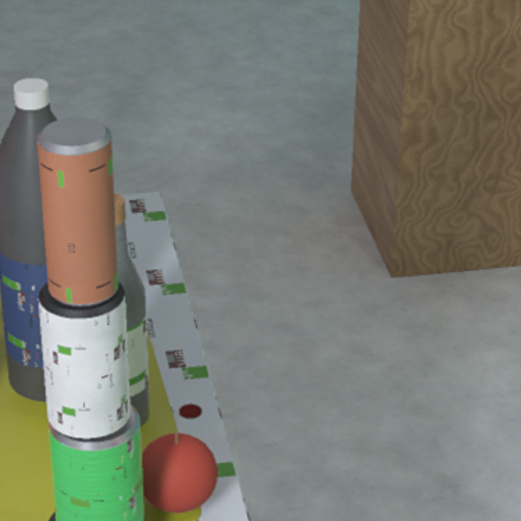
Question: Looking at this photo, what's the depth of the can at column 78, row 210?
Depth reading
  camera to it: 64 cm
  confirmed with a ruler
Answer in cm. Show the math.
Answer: Depth ~ 64.0 cm (from the question)
Answer: 64.0 cm
